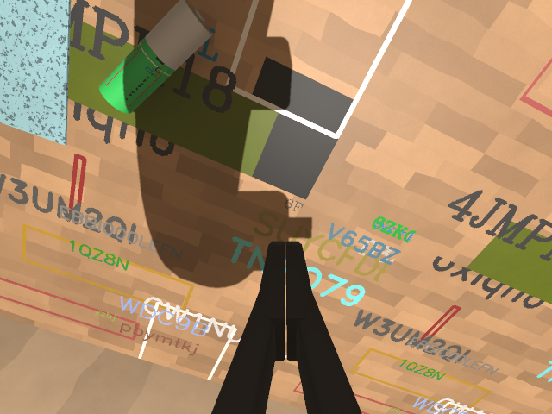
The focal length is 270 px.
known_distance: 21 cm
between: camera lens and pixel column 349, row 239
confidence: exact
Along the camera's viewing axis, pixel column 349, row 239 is 21 cm out.
